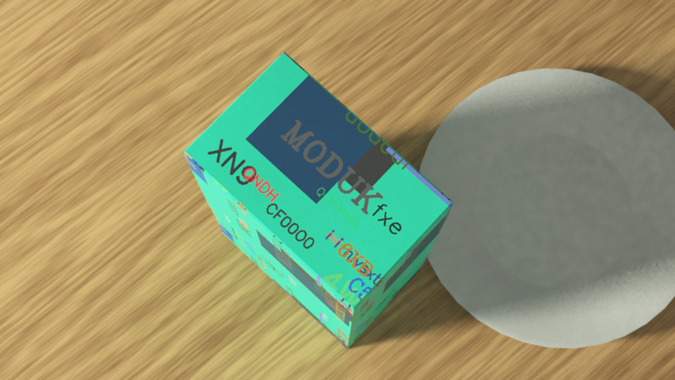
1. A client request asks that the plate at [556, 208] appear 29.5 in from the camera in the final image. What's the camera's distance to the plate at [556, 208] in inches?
23.6 in
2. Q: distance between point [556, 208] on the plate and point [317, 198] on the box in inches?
8.3 in
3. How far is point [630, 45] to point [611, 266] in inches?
5.2 in
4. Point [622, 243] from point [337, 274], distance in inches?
9.1 in
